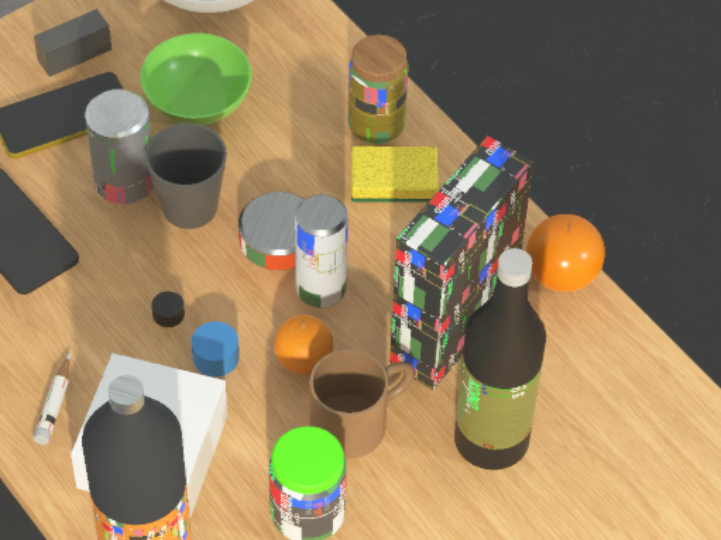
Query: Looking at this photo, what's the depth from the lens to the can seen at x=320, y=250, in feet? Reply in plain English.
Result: The camera sees the can seen at x=320, y=250 at a depth of 7.1 feet.
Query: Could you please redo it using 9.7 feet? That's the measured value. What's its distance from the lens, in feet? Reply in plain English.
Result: The camera is separated from the can seen at x=320, y=250 by 9.7 feet.
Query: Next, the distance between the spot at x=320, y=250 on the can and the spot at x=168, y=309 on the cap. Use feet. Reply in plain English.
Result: Measured point to point, the spot at x=320, y=250 on the can and the spot at x=168, y=309 on the cap are 0.8 feet apart.
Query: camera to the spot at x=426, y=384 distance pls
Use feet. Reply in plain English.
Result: Along the camera's viewing axis, the spot at x=426, y=384 is 9.8 feet out.
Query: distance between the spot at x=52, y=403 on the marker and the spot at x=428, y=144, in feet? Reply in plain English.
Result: The vector from the spot at x=52, y=403 on the marker to the spot at x=428, y=144 has a length of 2.3 feet.
